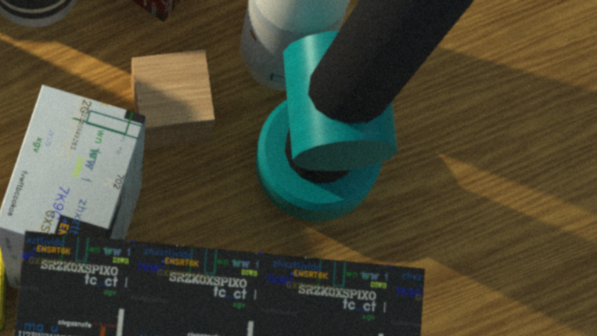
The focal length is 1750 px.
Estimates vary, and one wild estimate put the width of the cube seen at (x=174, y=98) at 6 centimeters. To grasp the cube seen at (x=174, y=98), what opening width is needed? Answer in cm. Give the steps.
Distance ≈ 115.0 cm
Opposite edges: (134, 104), (210, 95)
Span in pixels = √((210 - 134)² + (104 - 95)²) = 77 px
Physical span = distance · span in pixels / focal length = 115.0 · 77 / 1750 = 5.1 cm
